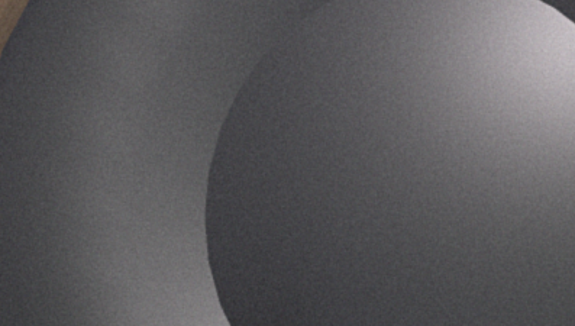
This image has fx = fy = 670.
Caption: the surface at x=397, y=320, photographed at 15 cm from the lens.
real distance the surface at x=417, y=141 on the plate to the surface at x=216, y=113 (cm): 4.5
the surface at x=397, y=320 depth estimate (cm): 15
